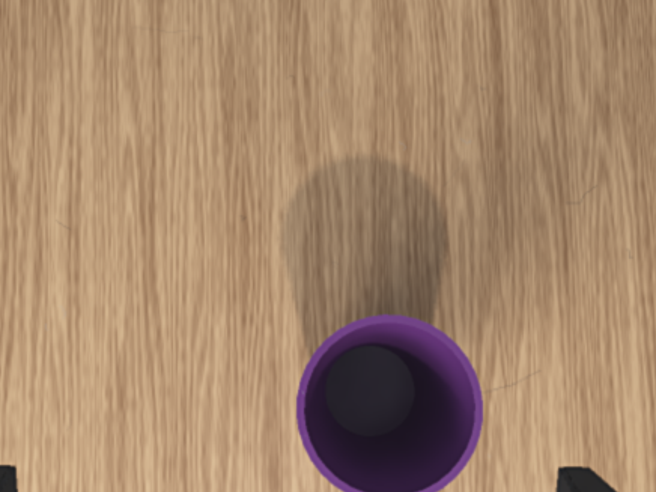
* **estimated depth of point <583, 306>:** 48cm
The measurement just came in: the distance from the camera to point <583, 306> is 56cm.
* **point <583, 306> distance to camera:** 56cm
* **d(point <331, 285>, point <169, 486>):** 15cm
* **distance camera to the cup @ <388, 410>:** 55cm
